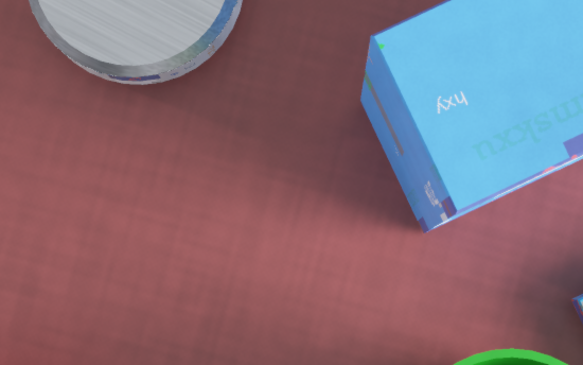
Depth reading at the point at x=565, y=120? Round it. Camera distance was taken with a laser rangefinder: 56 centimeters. 56 centimeters
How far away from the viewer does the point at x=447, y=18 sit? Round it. approximately 56 centimeters
